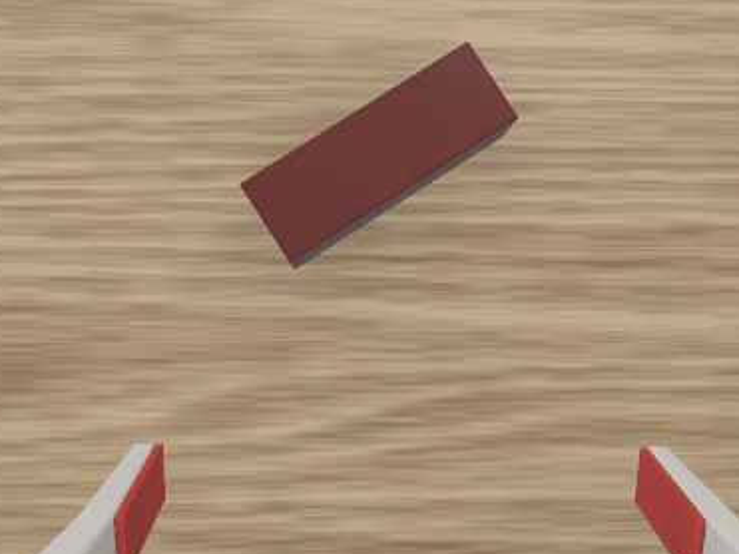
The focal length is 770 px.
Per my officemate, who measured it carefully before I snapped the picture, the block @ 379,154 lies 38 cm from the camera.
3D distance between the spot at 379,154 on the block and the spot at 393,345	10.5 cm.
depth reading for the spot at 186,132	42 cm.
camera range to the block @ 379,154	38 cm.
